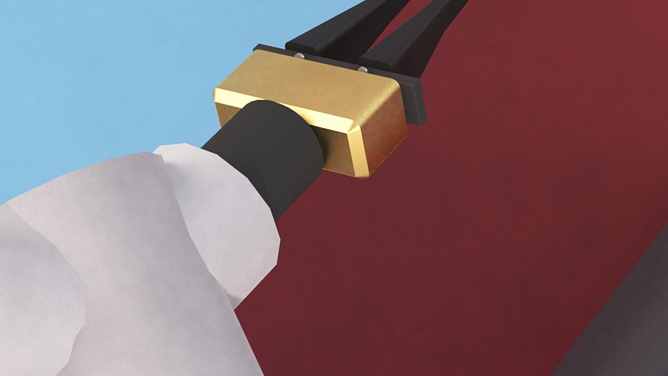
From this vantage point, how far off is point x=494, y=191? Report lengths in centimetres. The depth is 213.6cm.
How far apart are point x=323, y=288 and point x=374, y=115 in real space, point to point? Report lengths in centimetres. approx 129.5cm
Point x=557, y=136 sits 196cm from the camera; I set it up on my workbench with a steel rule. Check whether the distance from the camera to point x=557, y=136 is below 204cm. Yes.
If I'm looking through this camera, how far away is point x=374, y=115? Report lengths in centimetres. The camera is 76.2cm from point x=374, y=115.
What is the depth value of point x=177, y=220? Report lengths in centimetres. 69.3cm.
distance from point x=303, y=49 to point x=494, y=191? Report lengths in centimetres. 116cm
